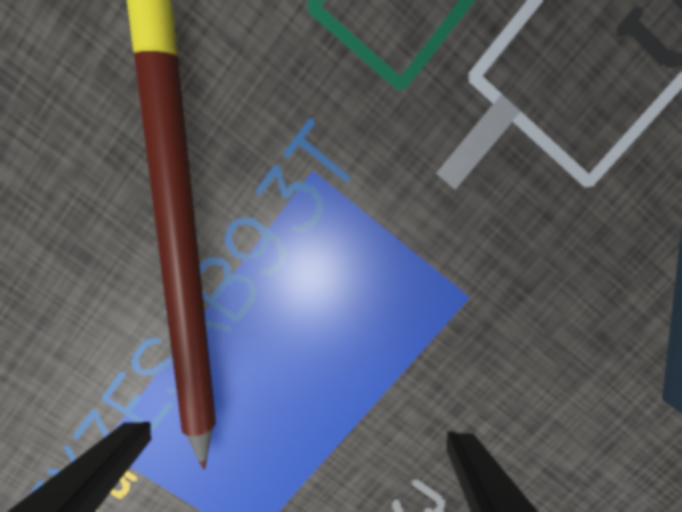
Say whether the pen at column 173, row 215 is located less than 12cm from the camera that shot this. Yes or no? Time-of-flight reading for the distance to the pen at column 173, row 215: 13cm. No
